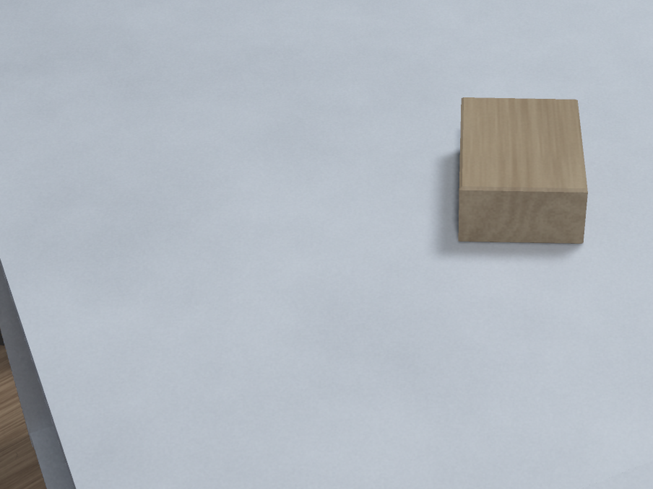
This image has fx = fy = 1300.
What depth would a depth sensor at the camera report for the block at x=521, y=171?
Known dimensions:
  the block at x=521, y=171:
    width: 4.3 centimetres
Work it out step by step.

Actual size = 4.3 cm, as given
Opposite edges: (459, 169), (585, 171)
Apparent size = sqrt((585 - 459)^2 + (171 - 169)^2) = 126 px
Depth = focal length * actual size / apparent size = 1300 * 4.3 / 126 = 44.4 cm
